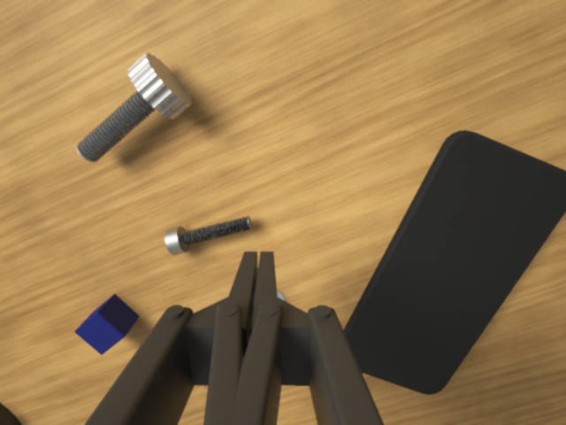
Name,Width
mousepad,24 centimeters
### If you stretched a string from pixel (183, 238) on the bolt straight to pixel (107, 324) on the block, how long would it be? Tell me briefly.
The distance is about 6.7 centimeters.

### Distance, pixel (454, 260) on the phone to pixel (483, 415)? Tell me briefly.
The distance is about 12.7 centimeters.

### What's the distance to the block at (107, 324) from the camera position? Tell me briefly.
About 20 centimeters from the camera.

